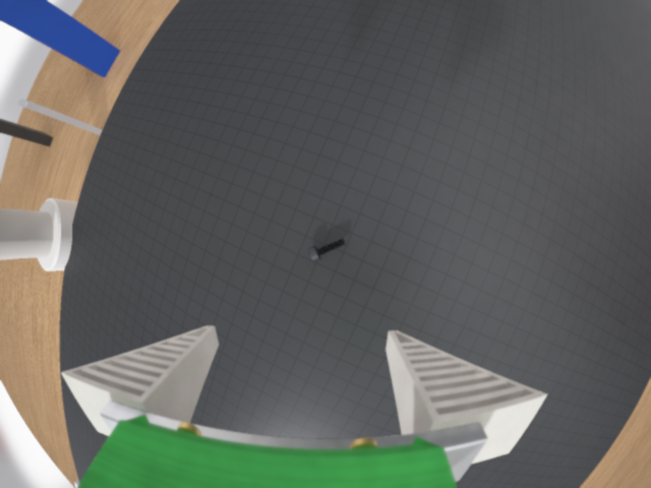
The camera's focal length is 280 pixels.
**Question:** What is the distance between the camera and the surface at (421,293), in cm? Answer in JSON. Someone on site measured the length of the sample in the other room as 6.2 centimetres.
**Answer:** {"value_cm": 17.2}

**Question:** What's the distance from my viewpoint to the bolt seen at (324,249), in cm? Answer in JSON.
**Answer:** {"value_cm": 17.6}

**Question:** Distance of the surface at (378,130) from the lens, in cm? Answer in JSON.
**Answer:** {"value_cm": 17.8}

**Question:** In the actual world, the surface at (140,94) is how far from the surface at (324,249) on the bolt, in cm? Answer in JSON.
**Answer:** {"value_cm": 25.1}

